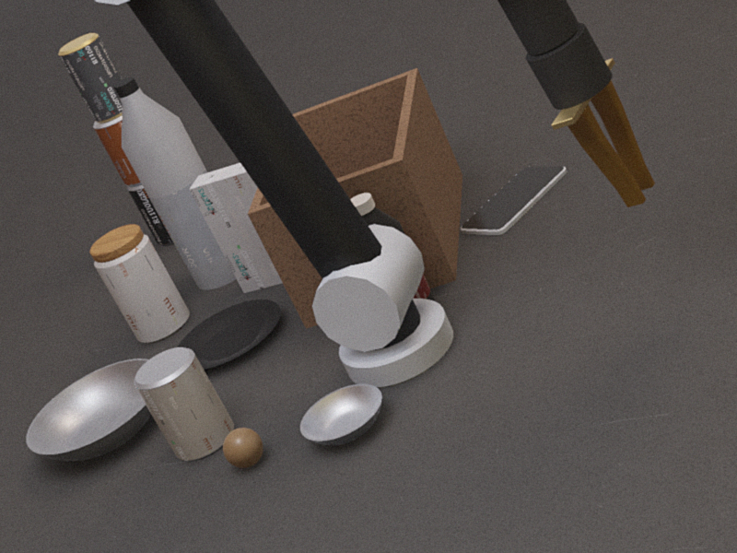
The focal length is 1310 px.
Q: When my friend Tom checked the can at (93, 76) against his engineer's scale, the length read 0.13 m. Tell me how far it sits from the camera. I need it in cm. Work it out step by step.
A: Real size = 13.0 cm (as stated)
Edges: (75, 40), (117, 116)
Size in pixels = √((117 - 75)² + (116 - 40)²) = 87 px
Distance = focal length × real size / size in pixels = 1310 × 13.0 / 87 = 195.7 cm
